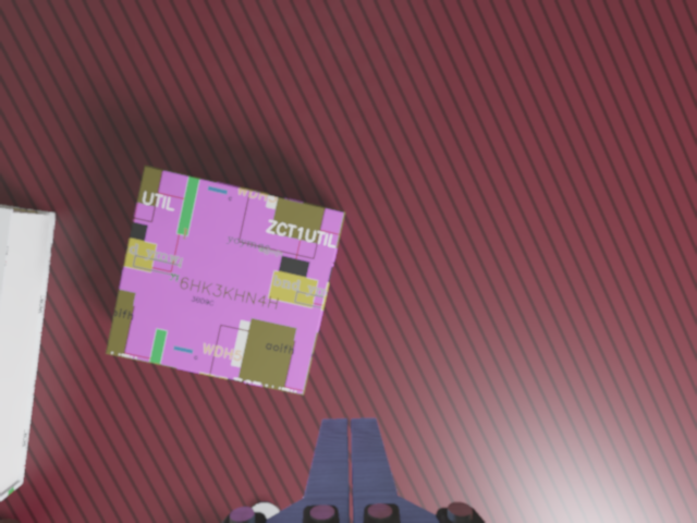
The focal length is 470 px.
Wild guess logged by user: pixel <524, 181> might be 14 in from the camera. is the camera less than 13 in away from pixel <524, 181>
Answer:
yes
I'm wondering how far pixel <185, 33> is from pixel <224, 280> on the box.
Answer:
approx. 5 in
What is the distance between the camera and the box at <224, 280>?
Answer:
approx. 9 in
